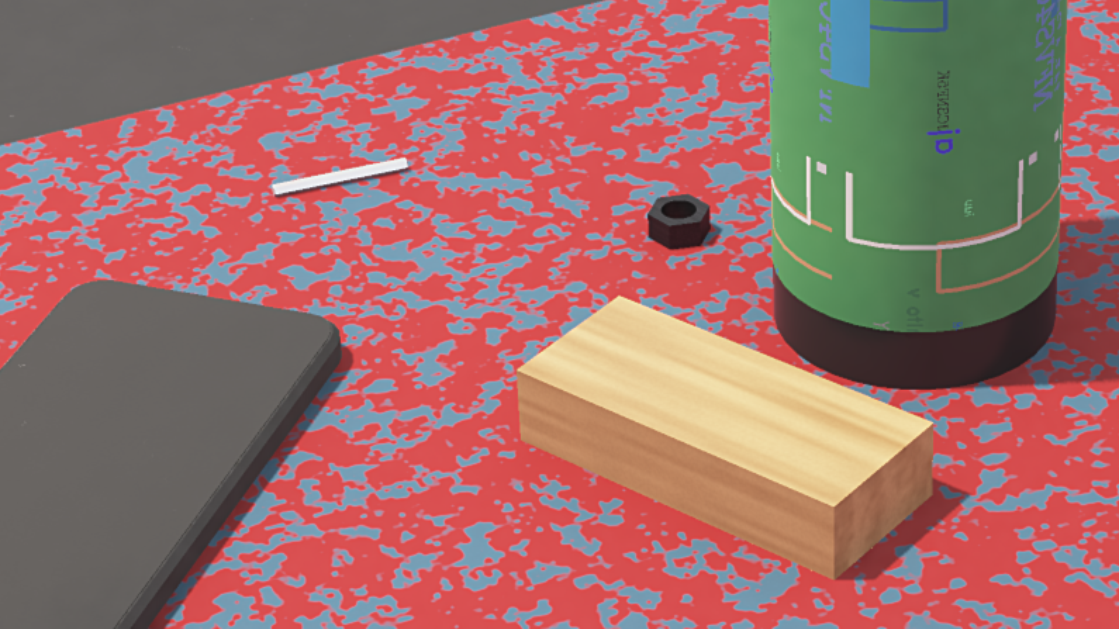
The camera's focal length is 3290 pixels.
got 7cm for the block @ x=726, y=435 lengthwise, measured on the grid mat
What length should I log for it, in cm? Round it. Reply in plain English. It's 7cm long.
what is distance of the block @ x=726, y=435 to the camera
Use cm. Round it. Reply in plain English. 54cm from the camera.
